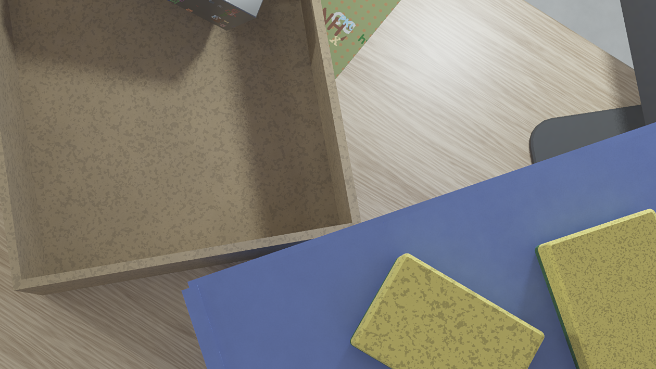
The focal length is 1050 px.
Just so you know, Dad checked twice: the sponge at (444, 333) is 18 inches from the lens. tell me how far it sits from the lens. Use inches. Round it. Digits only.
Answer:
18
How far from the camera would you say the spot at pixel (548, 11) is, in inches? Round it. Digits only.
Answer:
62
